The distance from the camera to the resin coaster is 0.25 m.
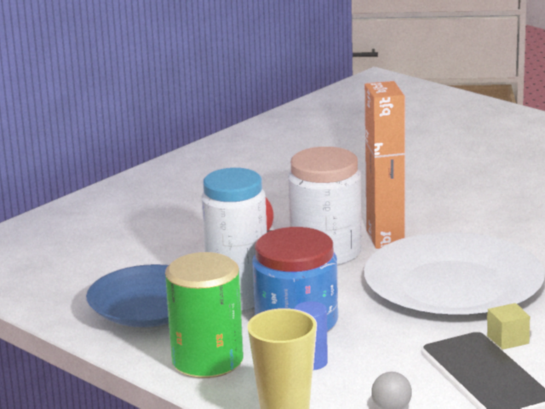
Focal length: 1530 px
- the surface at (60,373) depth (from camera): 2.13 m
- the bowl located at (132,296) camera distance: 1.71 m
